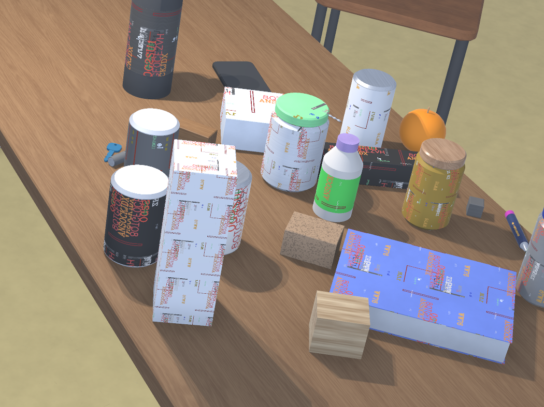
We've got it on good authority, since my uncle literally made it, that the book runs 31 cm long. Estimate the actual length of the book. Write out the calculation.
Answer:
True size ≈ 31.0 cm (given)
So the length is 31.0 cm.
